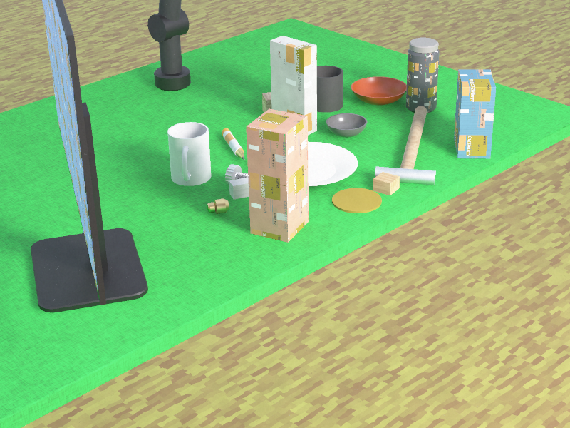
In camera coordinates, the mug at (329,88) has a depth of 7.4 ft.
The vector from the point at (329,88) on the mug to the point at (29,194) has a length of 2.2 ft.
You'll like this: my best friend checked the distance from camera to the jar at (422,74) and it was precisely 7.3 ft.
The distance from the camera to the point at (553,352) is 10 ft.
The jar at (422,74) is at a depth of 7.3 ft.
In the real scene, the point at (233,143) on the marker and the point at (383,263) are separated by 4.9 ft, point to point.
